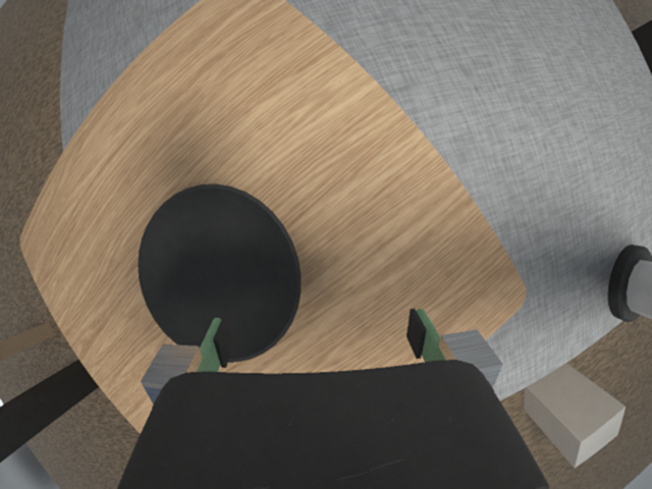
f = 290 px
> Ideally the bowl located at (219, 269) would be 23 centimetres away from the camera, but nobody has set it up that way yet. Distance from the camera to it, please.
22.5 centimetres.
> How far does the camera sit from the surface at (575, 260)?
21.4 centimetres.
